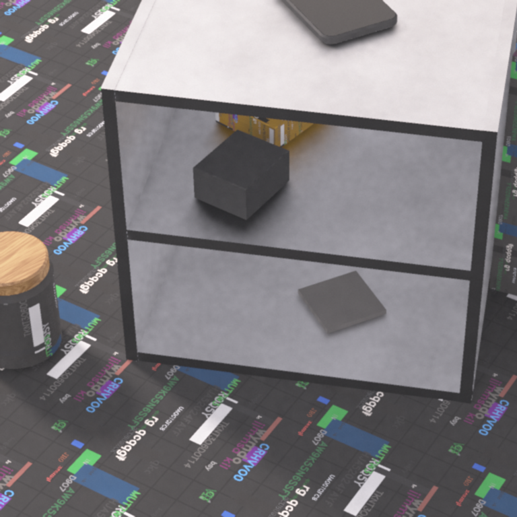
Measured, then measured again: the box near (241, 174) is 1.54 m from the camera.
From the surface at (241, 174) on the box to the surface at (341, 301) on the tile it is 0.21 m.
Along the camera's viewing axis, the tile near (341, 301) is 1.69 m out.
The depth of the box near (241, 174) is 1.54 m.
